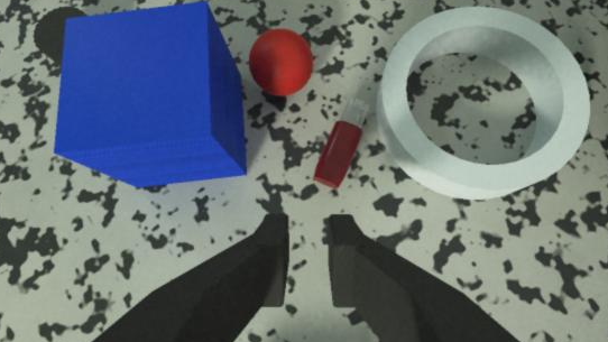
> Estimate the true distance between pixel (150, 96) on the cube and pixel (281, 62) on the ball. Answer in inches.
2.6 inches
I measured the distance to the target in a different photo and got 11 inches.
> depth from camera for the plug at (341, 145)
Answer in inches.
7.2 inches
